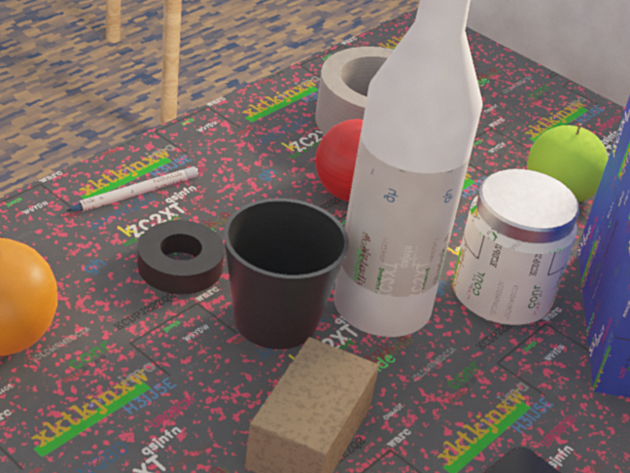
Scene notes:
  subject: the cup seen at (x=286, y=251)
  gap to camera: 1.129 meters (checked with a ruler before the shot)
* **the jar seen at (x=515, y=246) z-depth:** 1.093 meters
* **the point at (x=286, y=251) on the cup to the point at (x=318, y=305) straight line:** 0.085 meters
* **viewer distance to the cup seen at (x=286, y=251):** 1.129 meters
